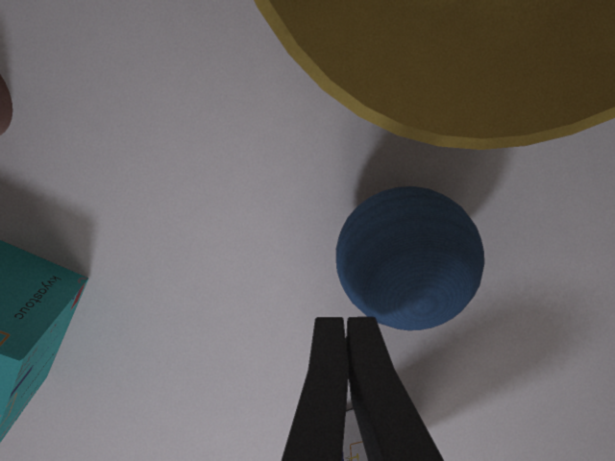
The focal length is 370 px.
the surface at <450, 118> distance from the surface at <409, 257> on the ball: 40 millimeters.
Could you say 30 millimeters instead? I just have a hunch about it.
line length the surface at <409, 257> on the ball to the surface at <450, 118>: 40 millimeters.
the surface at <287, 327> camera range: 186 millimeters.
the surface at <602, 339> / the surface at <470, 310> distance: 72 millimeters.
